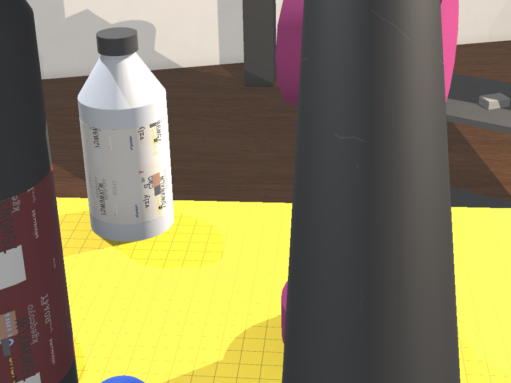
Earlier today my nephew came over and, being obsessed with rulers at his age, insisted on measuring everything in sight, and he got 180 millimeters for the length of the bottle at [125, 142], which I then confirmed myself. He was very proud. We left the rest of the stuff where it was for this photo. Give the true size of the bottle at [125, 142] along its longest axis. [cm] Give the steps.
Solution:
Real size = 18.0 cm (as stated)
No estimate is needed, so the answer is 18.0 cm.
